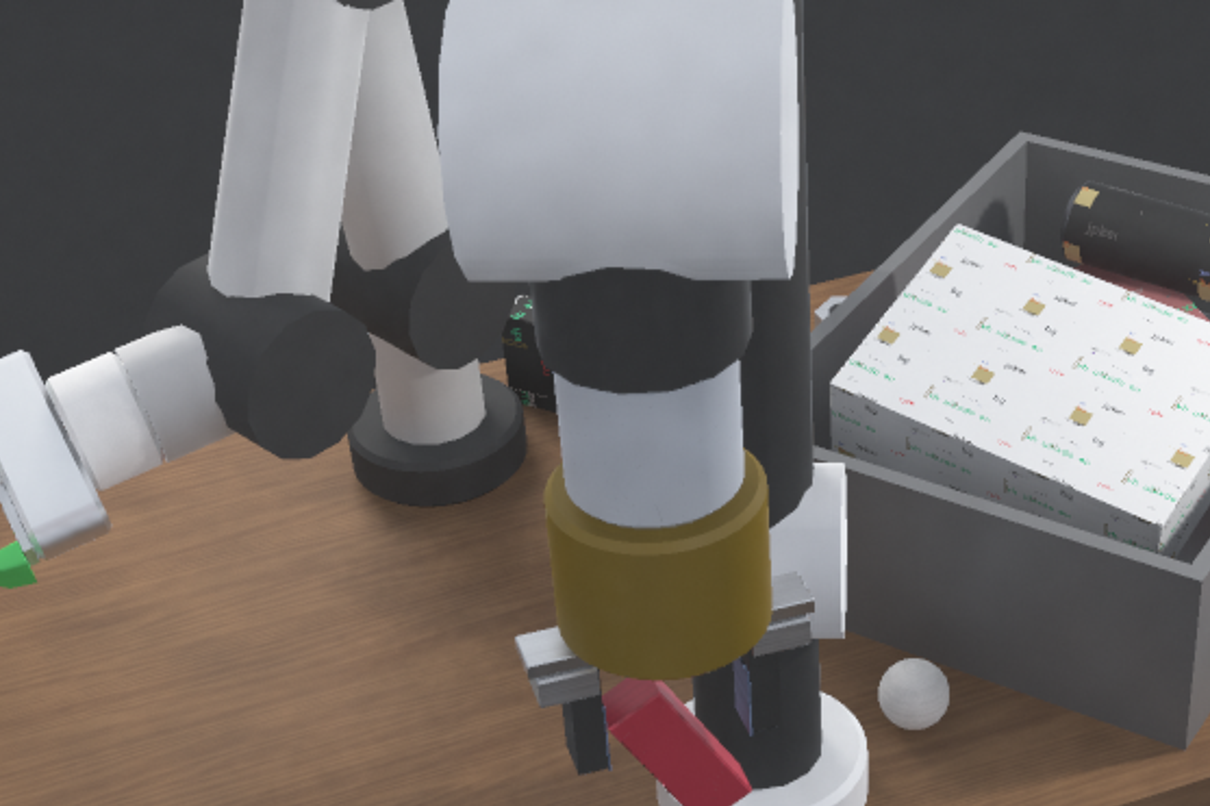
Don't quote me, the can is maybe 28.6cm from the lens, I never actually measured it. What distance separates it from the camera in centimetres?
144.4

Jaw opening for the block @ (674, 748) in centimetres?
2.5

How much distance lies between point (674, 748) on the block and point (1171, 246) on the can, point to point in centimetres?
75.8

